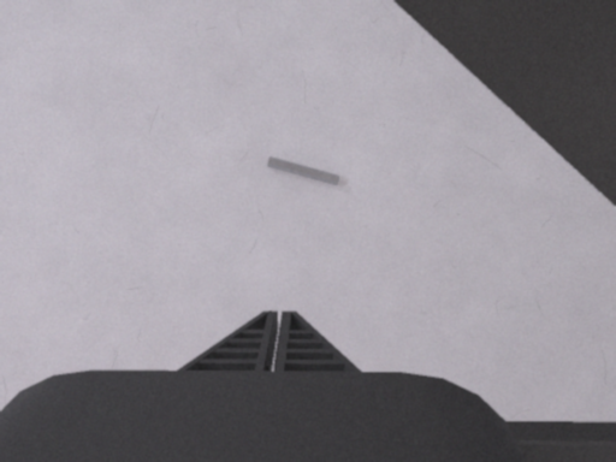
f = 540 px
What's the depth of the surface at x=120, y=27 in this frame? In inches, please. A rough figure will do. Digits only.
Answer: 17
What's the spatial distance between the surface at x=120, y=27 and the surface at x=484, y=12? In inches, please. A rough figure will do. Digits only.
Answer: 47
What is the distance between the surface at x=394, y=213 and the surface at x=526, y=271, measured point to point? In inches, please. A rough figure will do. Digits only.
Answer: 5
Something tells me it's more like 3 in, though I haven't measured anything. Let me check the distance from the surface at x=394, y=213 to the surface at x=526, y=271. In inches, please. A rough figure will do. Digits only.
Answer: 5
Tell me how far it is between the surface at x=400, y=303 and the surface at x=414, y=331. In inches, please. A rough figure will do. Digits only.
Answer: 1
